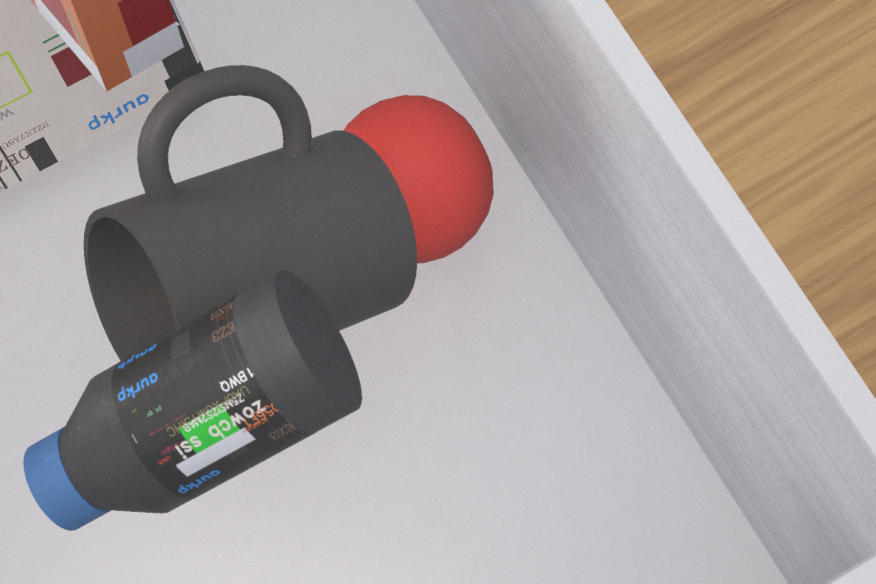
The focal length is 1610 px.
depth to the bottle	46.7cm.
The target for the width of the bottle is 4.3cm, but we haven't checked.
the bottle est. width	4.7cm.
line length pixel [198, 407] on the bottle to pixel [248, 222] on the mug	7.9cm.
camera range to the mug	52.2cm.
